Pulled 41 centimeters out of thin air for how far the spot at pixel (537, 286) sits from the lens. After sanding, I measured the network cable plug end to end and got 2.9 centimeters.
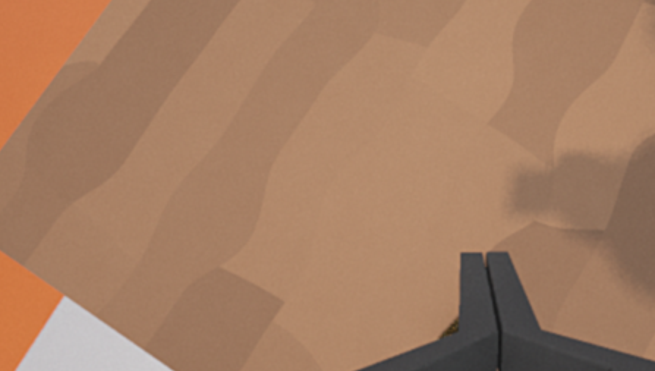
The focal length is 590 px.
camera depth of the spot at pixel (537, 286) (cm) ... 21.9
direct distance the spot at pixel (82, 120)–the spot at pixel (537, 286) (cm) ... 21.4
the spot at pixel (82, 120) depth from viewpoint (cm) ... 29.3
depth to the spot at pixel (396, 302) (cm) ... 23.3
